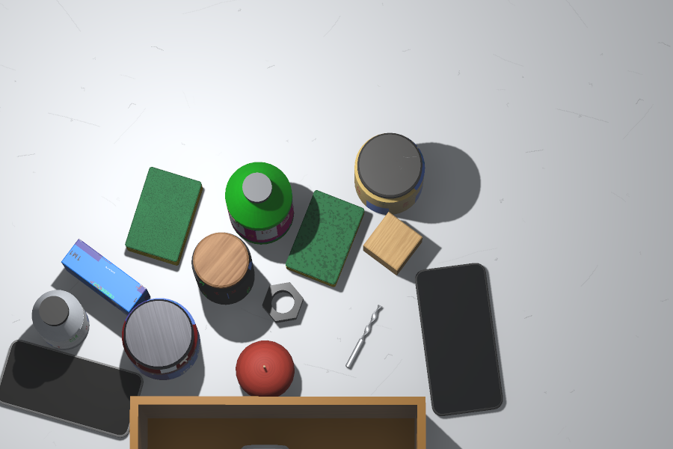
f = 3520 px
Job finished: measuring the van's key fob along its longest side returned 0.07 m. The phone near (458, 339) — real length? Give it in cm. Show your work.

Depth ≈ 374.9 cm
Opposite edges: (449, 266), (468, 412)
Apparent size = √((468 − 449)² + (412 − 266)²) = 147 px
Real size = depth × apparent size ÷ focal length = 374.9 × 147 ÷ 3520 = 15.7 cm
